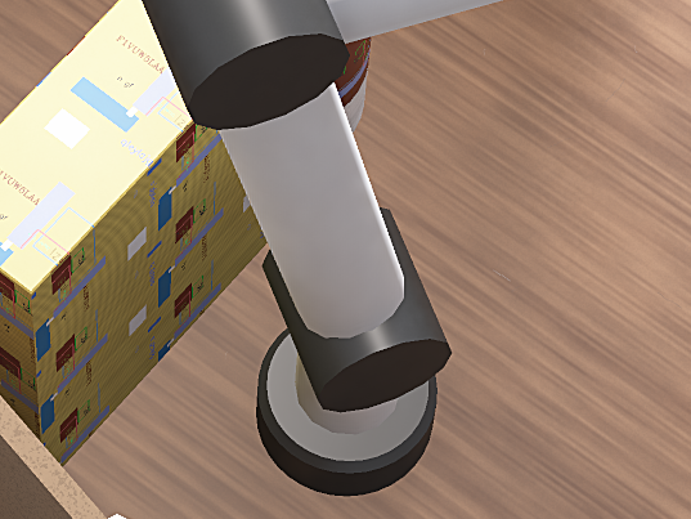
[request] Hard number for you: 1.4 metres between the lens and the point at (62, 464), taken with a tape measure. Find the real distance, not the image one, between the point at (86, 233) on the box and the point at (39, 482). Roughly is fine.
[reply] Approximately 0.1 metres
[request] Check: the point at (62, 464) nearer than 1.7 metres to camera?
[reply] Yes
